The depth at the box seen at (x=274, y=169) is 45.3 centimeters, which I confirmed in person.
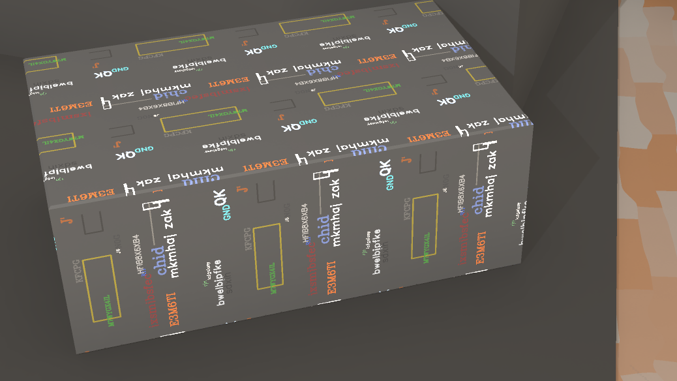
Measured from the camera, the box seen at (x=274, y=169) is 45.3 centimeters away.
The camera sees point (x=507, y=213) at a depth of 49.9 centimeters.
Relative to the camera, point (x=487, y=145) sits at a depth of 47.6 centimeters.
